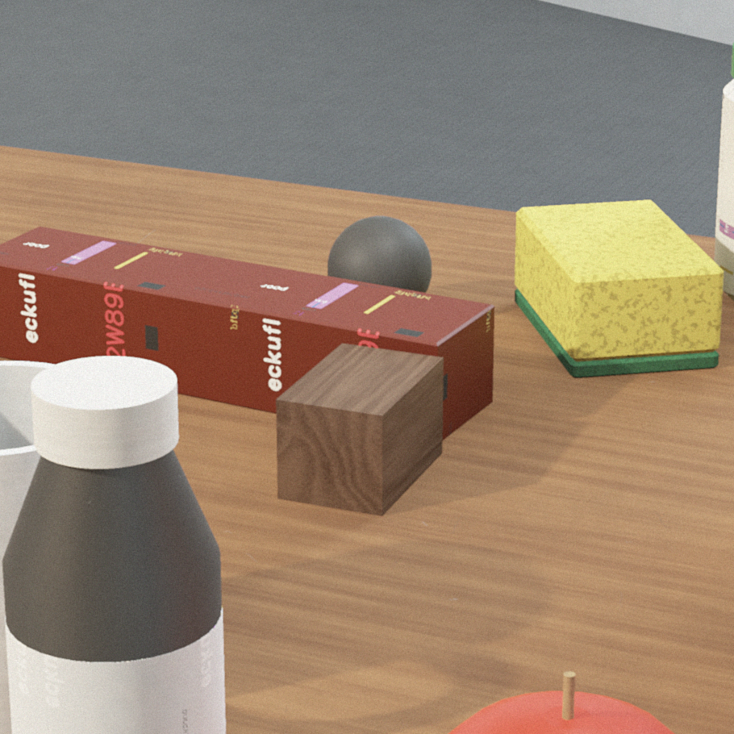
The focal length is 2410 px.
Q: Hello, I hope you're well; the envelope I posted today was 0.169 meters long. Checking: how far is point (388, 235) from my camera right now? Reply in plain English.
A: The depth at point (388, 235) is 0.897 meters.
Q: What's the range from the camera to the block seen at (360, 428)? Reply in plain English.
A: Relative to the camera, the block seen at (360, 428) sits at a depth of 0.743 meters.
